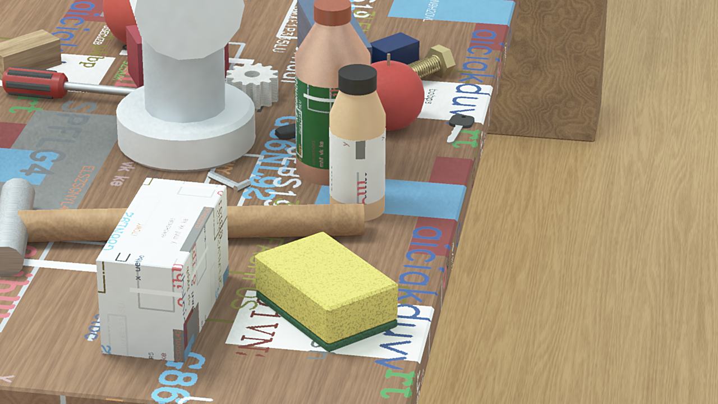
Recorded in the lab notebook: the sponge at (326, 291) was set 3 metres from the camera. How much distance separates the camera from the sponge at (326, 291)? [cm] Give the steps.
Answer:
Depth = 300.0 cm (given)
Answer: 300.0 cm
